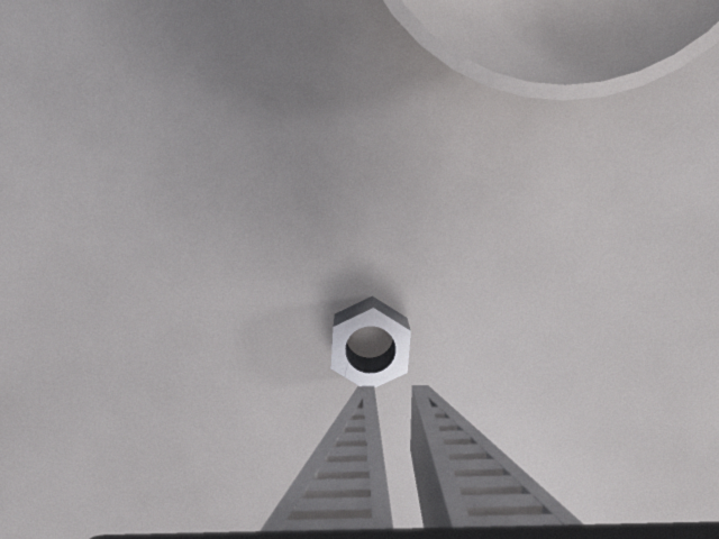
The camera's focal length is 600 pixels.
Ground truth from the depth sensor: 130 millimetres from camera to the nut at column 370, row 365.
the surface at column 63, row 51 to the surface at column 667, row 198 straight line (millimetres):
127
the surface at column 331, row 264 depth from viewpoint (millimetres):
129
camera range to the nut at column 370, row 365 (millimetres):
130
